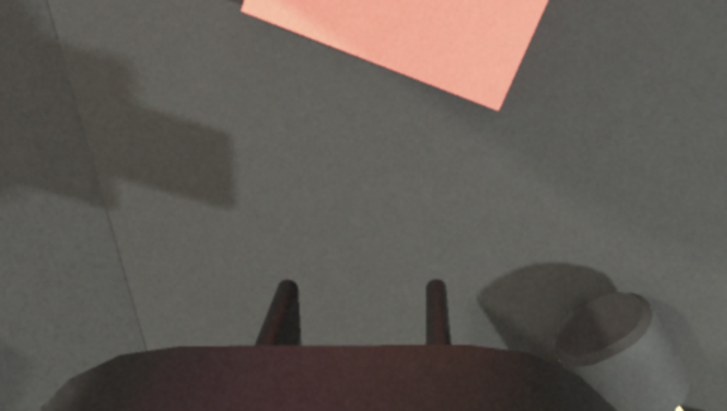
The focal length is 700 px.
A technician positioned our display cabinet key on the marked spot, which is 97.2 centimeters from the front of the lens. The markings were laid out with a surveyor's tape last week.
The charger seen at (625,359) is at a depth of 15.8 centimeters.
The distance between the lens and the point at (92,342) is 19.2 centimeters.
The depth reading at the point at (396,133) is 16.4 centimeters.
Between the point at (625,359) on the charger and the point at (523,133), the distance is 5.7 centimeters.
